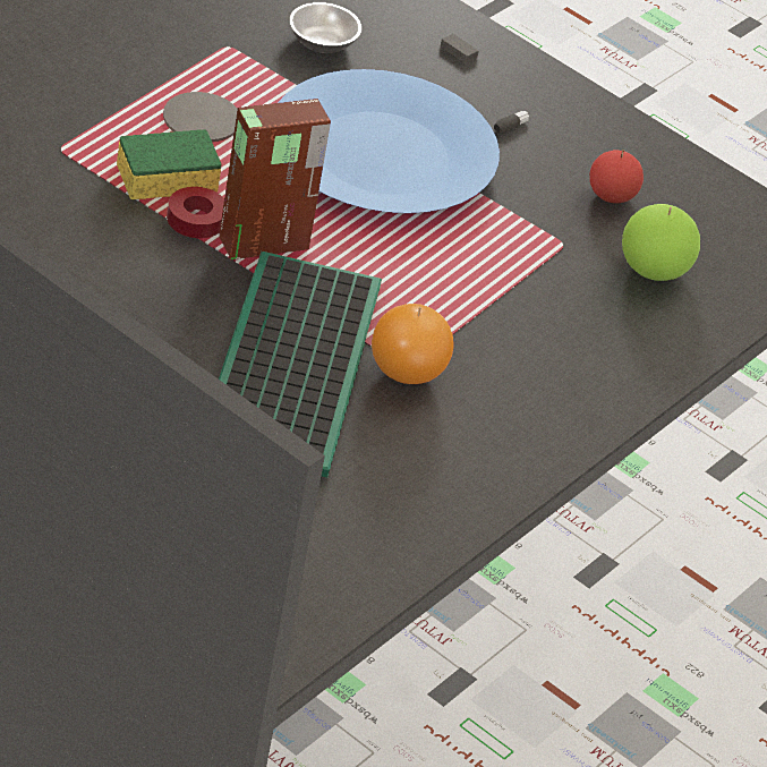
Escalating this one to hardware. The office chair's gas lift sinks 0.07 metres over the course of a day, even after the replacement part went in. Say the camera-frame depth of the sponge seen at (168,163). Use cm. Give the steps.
True span ~ 10.7 cm
Edge pixels: (118, 168), (219, 160)
Span in the image = sqrt((219 - 118)**2 + (168 - 160)**2) = 101 px
Focal length ~ 2850 px
Distance = focal length * true span / span in the image = 2850 * 10.7 / 101 = 301.9 cm
